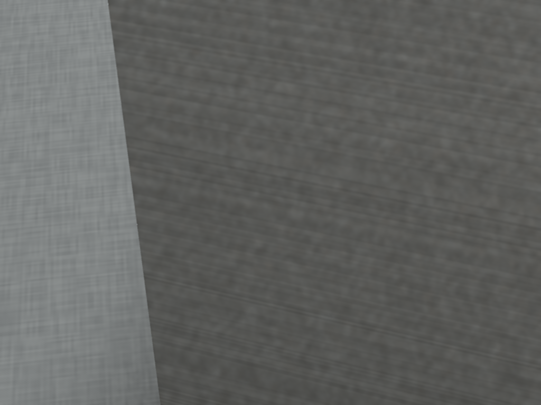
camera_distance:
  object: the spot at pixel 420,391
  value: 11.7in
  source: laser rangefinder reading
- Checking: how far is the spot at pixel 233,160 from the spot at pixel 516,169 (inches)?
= 2.3
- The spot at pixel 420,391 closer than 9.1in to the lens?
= No.
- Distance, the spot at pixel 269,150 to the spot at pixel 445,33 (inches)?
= 1.9
